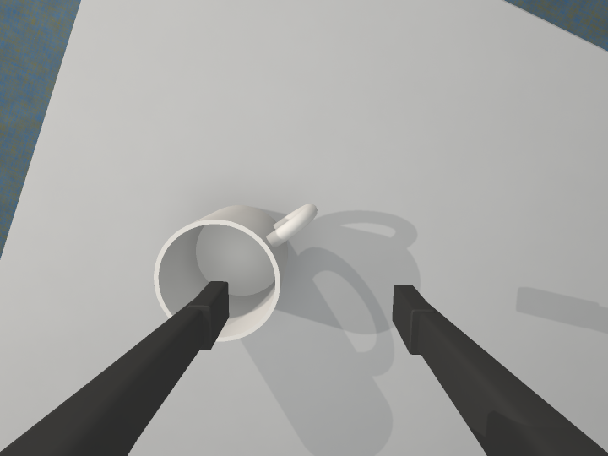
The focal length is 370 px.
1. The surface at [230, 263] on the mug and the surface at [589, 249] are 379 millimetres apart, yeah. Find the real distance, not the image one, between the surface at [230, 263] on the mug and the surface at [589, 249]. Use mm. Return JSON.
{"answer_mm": 379}
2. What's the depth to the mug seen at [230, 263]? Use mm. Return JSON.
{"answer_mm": 396}
